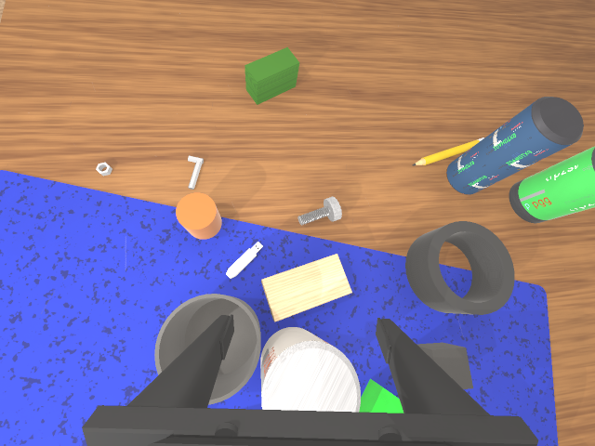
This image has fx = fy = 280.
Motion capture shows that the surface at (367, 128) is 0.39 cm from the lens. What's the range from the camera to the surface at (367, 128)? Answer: 0.39 cm can't be right. It looks like about 0.39 m.
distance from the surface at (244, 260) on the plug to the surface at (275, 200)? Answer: 0.085 m
